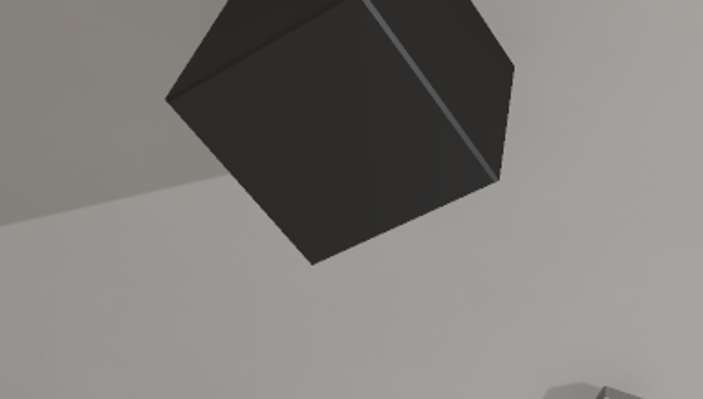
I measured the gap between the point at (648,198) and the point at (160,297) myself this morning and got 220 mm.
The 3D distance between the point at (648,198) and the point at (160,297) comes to 220 mm.
